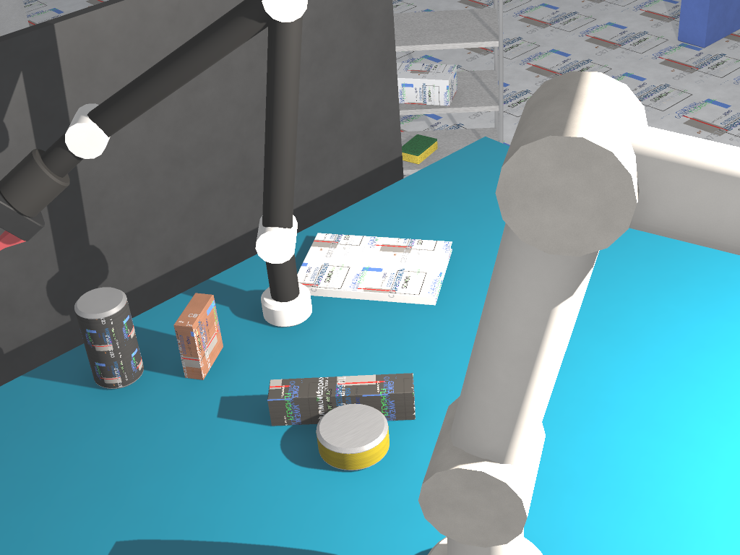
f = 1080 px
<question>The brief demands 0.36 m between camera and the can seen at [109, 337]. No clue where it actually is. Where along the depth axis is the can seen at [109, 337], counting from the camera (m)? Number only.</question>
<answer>1.36</answer>
